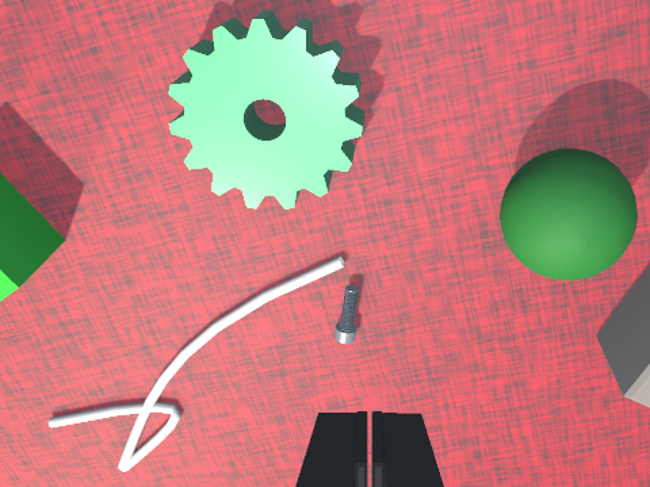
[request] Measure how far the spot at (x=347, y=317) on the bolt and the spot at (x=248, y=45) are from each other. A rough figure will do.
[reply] about 10 cm
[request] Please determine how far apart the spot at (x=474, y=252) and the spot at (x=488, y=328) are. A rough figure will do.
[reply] about 3 cm
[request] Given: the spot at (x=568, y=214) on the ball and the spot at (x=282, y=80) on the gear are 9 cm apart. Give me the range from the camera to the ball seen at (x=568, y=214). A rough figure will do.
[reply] about 19 cm
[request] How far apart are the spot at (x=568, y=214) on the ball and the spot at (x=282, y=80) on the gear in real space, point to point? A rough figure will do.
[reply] 9 cm
